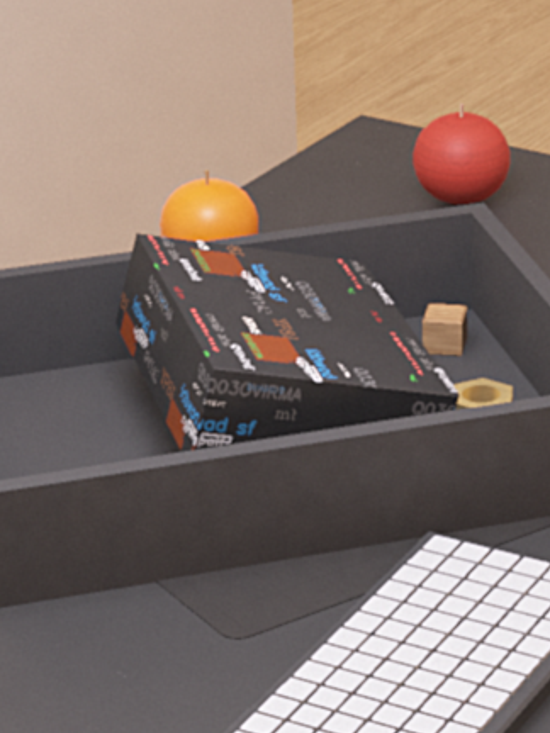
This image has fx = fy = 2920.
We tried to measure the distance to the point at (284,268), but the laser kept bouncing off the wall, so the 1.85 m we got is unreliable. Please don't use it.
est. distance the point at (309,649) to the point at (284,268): 0.36 m
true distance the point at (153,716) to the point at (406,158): 0.79 m
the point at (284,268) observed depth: 1.88 m
